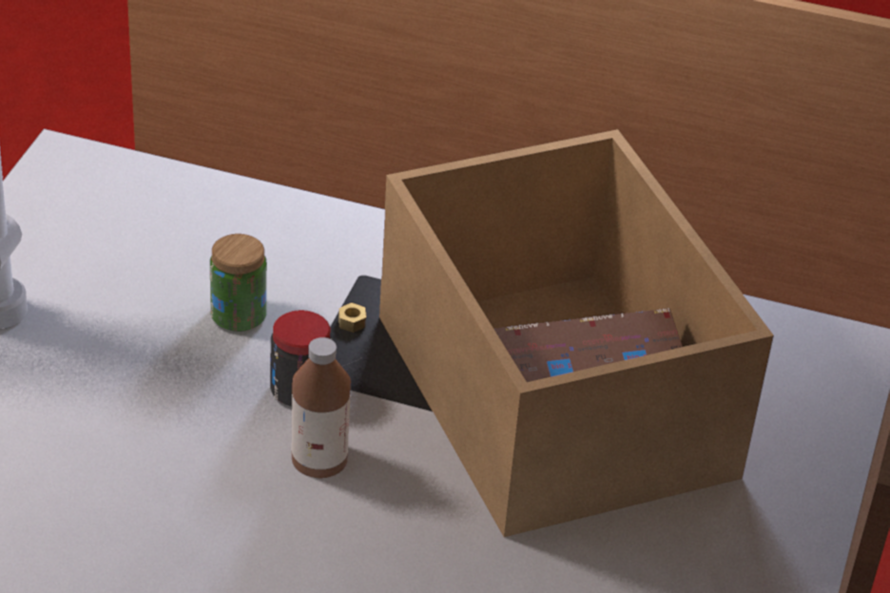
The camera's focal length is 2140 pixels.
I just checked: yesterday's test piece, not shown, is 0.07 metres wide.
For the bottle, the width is 0.07 metres.
